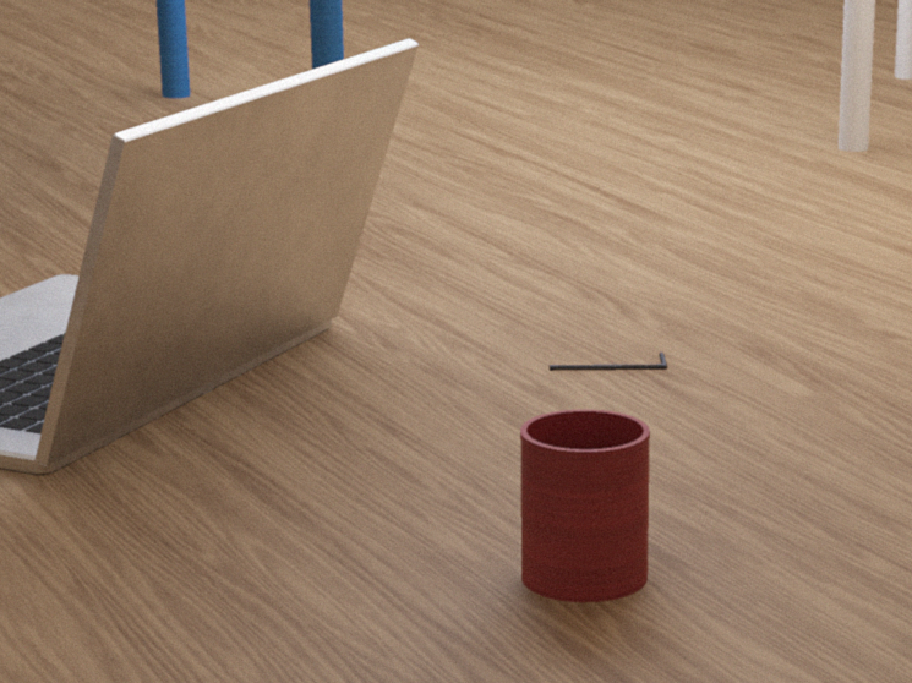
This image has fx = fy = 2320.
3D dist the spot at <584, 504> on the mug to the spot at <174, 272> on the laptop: 34.3 cm
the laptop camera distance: 134 cm
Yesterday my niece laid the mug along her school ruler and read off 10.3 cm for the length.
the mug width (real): 6.3 cm
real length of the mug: 10.3 cm
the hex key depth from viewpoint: 152.1 cm
